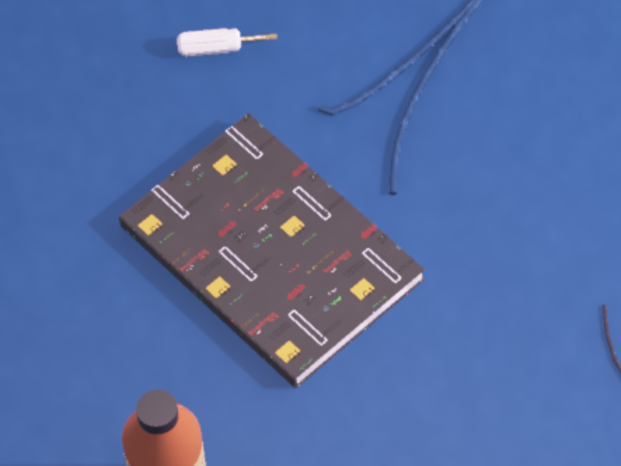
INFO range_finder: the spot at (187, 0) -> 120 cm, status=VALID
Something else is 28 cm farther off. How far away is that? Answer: 148 cm.
